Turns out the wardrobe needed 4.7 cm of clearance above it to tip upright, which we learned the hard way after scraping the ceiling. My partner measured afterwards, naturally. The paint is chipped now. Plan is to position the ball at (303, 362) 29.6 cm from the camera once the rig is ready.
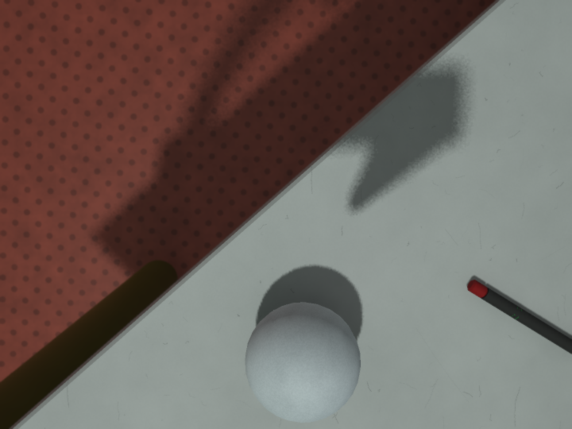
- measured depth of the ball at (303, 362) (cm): 22
